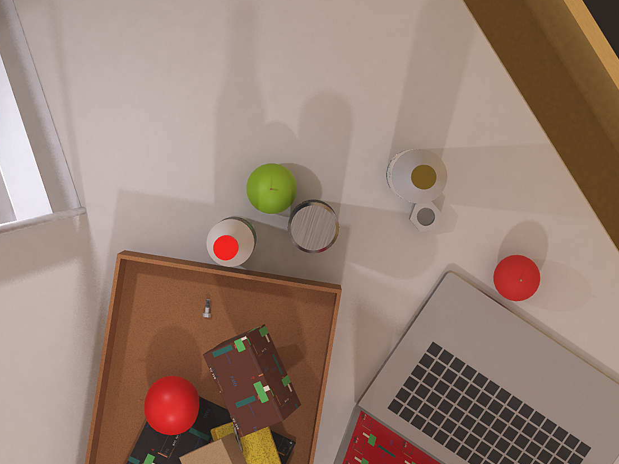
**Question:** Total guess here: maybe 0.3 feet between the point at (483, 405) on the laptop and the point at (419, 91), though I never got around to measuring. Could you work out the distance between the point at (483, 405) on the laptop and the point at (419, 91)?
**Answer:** Approx. 1.4 feet.

